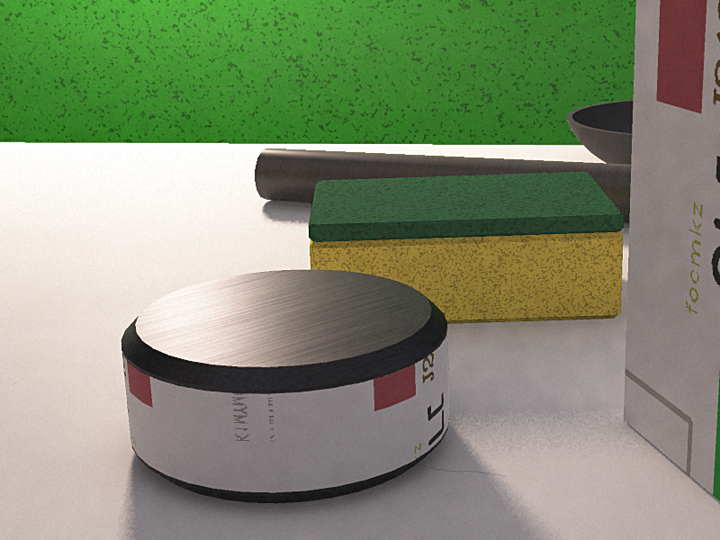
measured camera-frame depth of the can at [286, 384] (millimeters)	274
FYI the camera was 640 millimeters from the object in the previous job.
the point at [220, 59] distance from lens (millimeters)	989
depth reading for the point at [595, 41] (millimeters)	923
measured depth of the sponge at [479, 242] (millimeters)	393
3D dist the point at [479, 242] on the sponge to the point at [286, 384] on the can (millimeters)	136
